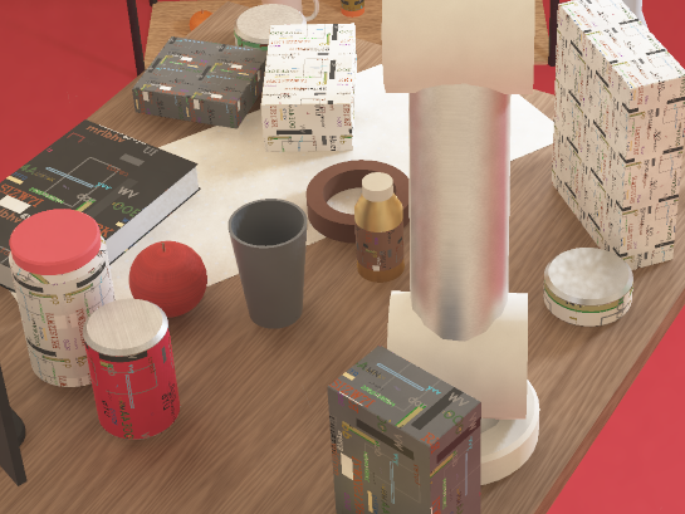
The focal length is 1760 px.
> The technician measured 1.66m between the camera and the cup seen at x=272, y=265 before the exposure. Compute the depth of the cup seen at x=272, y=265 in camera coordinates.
1.66m
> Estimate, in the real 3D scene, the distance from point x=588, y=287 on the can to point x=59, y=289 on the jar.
around 0.5m
